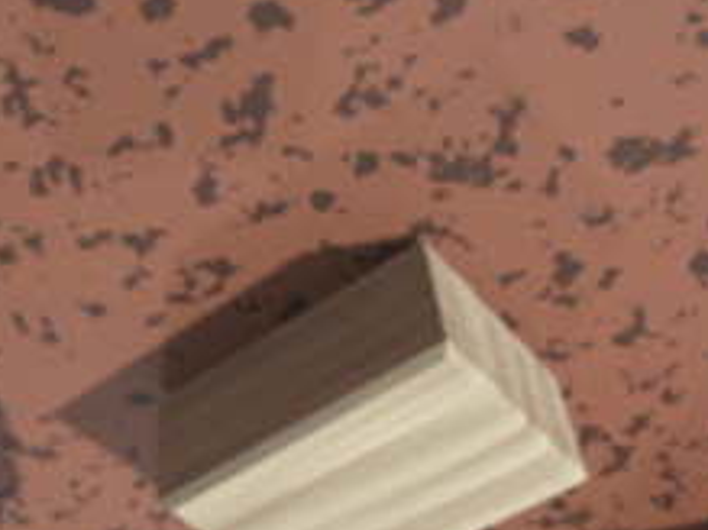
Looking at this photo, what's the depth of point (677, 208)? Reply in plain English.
Point (677, 208) is at a depth of 127 mm.
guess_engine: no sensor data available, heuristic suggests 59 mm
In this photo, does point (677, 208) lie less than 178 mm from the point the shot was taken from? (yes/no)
yes
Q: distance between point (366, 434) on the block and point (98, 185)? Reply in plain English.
A string stretched from point (366, 434) on the block to point (98, 185) would measure 38 mm.
